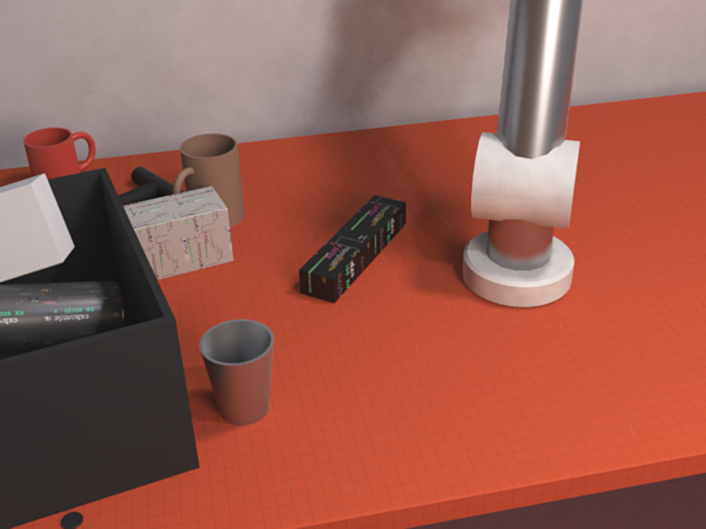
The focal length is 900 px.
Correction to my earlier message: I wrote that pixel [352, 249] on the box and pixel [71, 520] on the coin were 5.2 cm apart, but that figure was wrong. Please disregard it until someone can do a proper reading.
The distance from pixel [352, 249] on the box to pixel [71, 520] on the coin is 45 cm.
